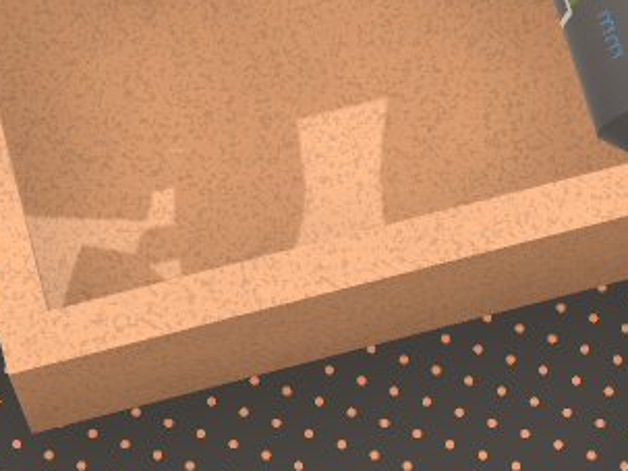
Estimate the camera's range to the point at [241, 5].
56.6 centimeters

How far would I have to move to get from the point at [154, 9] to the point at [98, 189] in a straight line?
5.7 centimeters

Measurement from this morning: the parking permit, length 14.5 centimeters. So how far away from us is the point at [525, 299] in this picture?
54.2 centimeters

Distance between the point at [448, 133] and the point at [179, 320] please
12.8 centimeters

